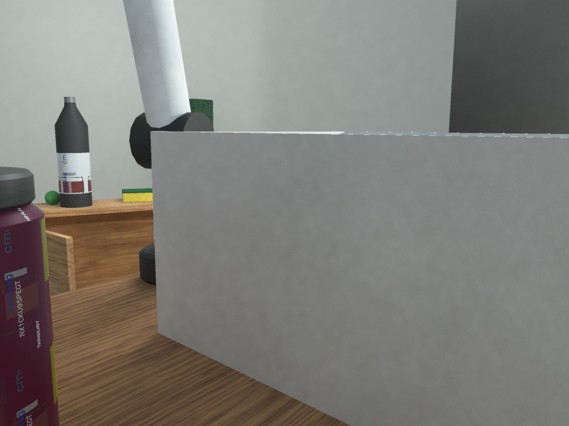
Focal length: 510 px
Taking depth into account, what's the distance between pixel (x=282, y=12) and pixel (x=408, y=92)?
112.3 centimeters
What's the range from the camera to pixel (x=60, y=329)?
44.1 centimeters
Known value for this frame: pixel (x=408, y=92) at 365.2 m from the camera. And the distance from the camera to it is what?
I think there's been a mix-up: it looks like 365.2 centimeters, not 365.2 m.
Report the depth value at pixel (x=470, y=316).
24.2 centimeters
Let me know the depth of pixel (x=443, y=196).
24.4 centimeters
